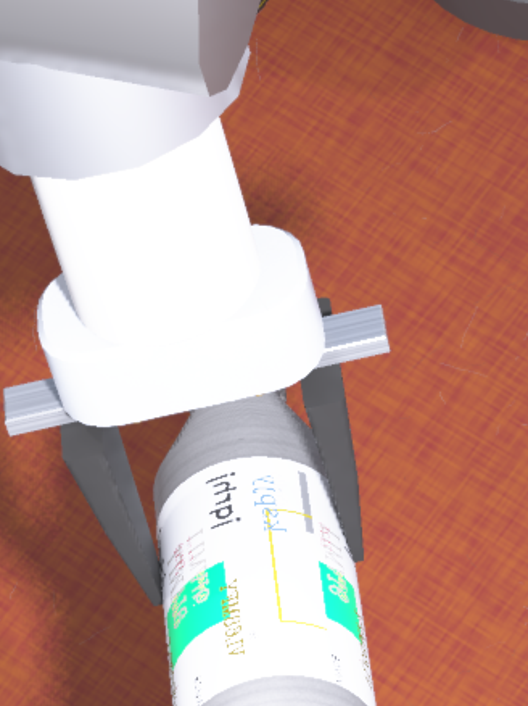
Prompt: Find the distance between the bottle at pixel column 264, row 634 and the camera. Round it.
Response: 100 cm or so.

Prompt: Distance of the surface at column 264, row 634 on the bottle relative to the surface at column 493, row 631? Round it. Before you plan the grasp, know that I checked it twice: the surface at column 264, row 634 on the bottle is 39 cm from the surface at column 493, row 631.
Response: No need to estimate: it's 39 cm.

